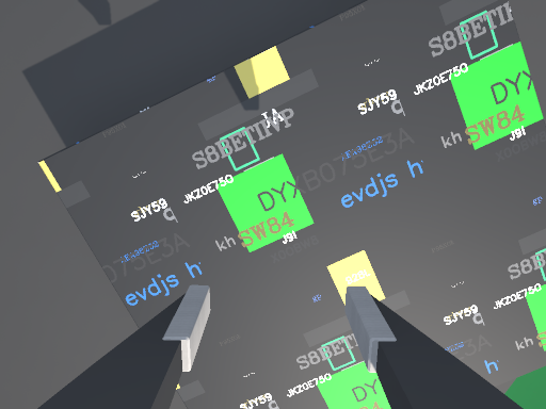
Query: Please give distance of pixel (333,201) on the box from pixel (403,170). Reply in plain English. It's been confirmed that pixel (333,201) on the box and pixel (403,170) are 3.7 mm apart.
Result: I think there's been a mix-up: it looks like 3.7 cm, not 3.7 mm.
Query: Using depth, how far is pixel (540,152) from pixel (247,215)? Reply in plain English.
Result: Around 14.4 cm, point to point.
